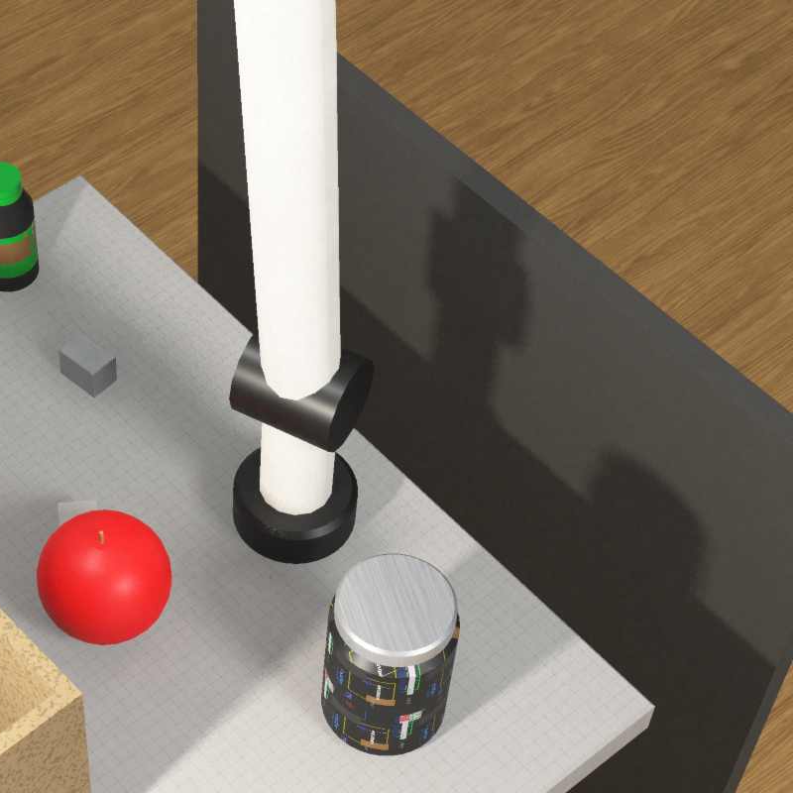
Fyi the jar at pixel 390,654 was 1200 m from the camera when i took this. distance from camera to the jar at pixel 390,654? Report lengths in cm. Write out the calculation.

1200 m can't be right, so I'll go by the picture.
Real size ≈ 7.3 cm
Edge pixels: (326, 644), (452, 665)
Apparent size = √((452 - 326)² + (665 - 644)²) = 128 px
Focal length ≈ 2060 px
Distance from the camera = focal length × real size / apparent size = 2060 × 7.3 / 128 = 117.5 cm
